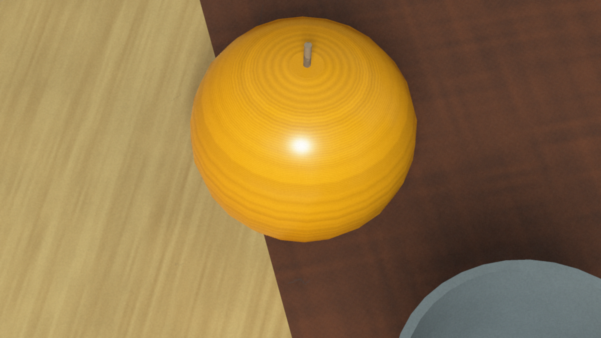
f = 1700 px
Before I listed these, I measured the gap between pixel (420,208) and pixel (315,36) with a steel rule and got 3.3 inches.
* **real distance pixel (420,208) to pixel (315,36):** 3.3 inches
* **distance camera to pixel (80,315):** 22.9 inches
